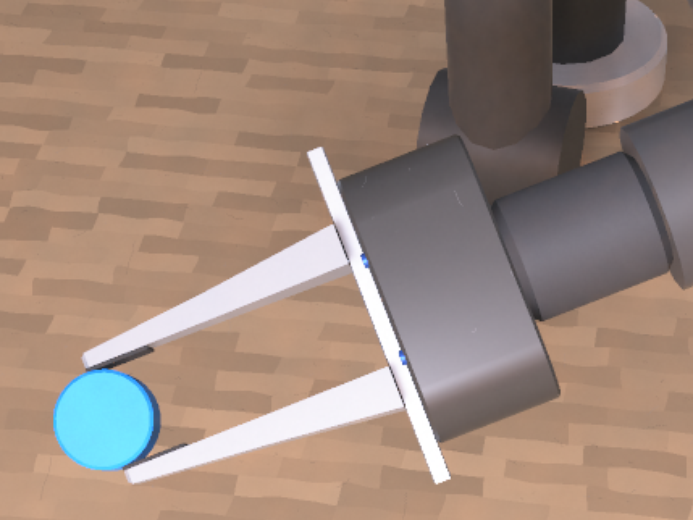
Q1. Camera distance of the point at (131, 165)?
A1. Approximately 150.9 cm

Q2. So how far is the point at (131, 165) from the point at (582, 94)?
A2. Approximately 31.8 cm

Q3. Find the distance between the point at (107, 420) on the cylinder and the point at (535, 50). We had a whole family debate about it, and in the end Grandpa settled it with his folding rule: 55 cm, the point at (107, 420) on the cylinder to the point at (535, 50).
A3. 55 cm

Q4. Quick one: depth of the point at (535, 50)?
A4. Approximately 127.2 cm

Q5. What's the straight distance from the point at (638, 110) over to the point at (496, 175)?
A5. Approximately 24.8 cm

